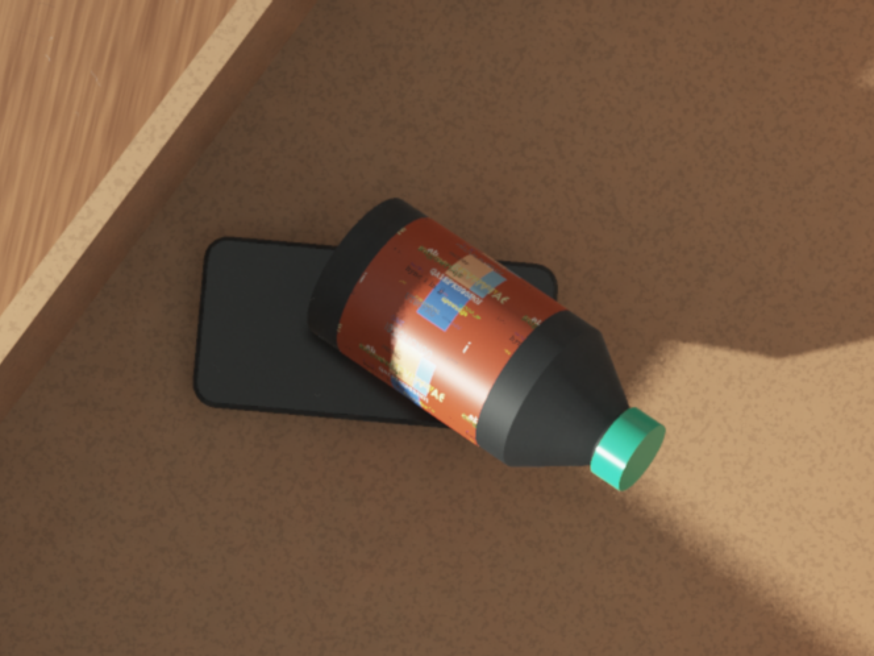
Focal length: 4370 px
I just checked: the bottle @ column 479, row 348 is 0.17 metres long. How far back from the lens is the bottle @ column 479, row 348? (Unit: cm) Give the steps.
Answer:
Real size = 17.0 cm, as given
Edge pixels: (335, 252), (650, 462)
Apparent size = sqrt((650 - 335)^2 + (462 - 252)^2) = 379 px
Distance from the camera = focal length * real size / apparent size = 4370 * 17.0 / 379 = 196.0 cm
